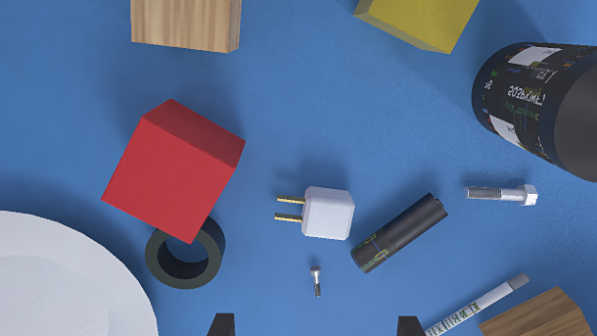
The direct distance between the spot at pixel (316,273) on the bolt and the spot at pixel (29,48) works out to 21.8 cm.
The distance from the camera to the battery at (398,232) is 24.8 cm.
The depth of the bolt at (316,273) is 26.8 cm.
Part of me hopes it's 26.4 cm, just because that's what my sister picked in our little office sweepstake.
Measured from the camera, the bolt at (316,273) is 26.8 cm away.
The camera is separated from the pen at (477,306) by 28.2 cm.
